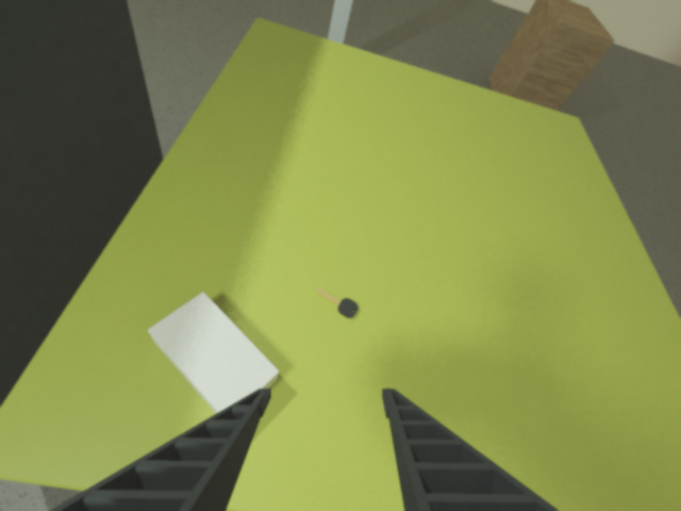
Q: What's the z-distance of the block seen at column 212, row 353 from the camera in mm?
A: Roughly 288mm.
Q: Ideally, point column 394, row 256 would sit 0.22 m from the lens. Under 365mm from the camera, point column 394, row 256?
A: no
